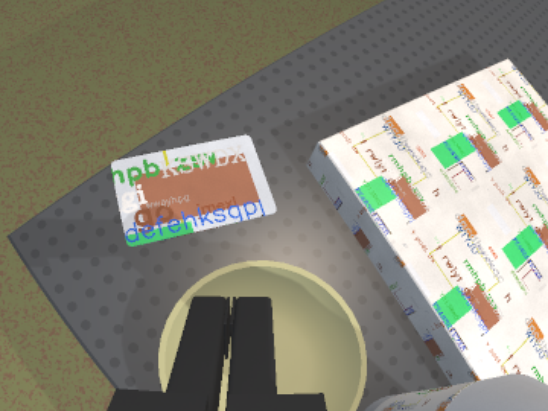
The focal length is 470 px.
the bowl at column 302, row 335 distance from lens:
0.236 m
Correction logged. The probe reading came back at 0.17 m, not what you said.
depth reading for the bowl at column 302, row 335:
0.17 m
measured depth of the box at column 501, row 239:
0.184 m
